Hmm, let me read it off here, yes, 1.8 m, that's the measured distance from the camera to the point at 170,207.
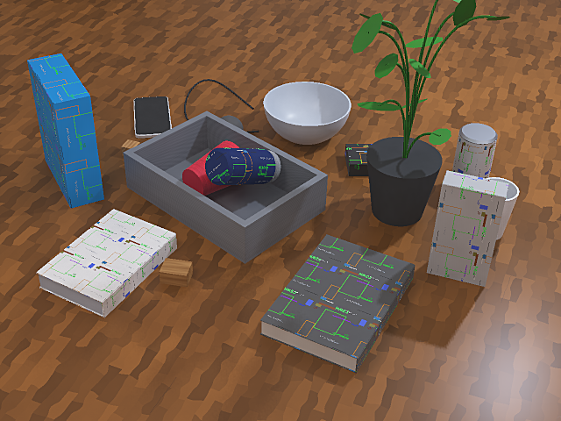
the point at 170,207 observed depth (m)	1.8
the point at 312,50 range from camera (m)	2.5
